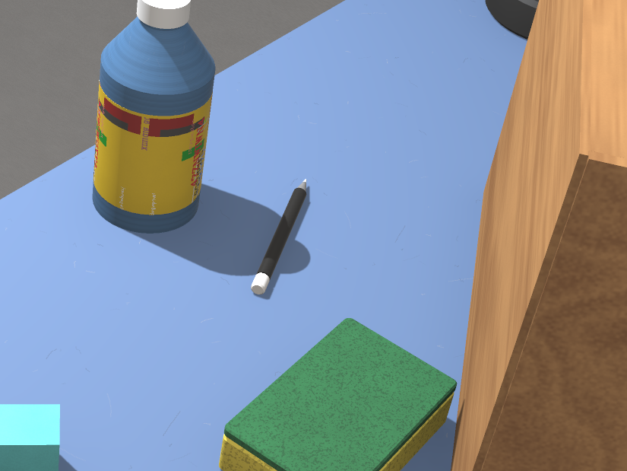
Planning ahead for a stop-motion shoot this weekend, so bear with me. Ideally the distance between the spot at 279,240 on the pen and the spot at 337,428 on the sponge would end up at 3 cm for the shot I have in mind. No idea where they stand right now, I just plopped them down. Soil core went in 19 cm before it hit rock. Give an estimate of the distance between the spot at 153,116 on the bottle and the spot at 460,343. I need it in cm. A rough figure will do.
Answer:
approx. 22 cm
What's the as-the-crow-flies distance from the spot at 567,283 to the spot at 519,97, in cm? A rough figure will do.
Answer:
approx. 29 cm
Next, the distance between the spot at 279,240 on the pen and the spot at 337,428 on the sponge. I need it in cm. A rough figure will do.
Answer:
approx. 18 cm
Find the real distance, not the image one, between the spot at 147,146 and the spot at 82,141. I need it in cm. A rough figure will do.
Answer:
approx. 154 cm
